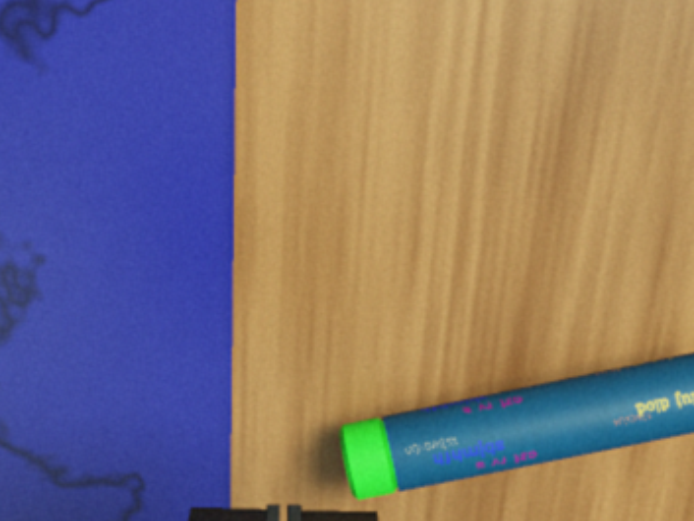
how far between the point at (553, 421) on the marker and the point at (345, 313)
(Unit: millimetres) 43 millimetres
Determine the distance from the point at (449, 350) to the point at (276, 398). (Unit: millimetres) 36 millimetres
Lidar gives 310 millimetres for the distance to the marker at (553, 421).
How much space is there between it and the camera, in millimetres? 310 millimetres
